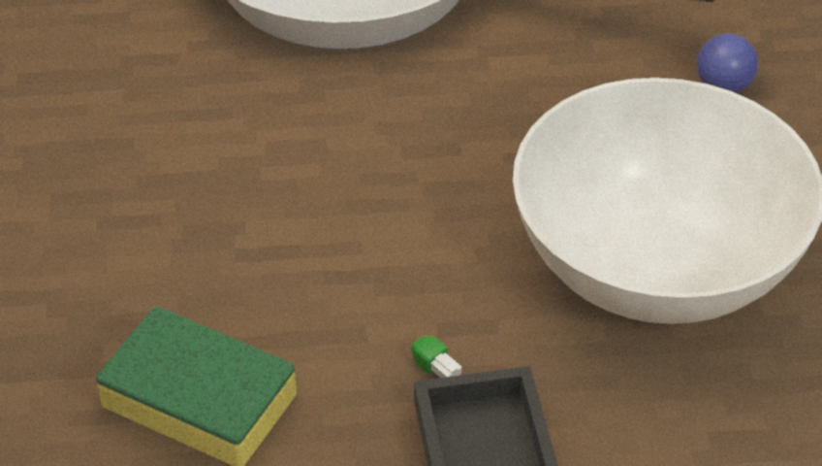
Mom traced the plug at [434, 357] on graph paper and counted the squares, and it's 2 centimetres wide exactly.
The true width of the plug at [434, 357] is 2 centimetres.
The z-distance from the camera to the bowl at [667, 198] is 123.6 centimetres.
